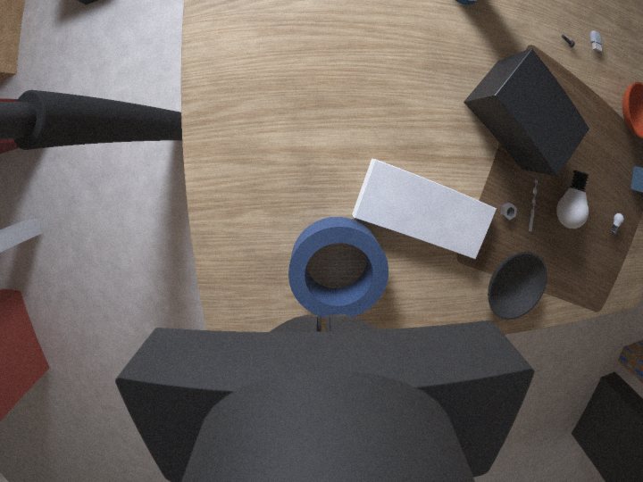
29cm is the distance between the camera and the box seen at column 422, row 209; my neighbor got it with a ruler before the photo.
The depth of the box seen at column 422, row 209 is 29cm.
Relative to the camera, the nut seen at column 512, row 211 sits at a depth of 31cm.
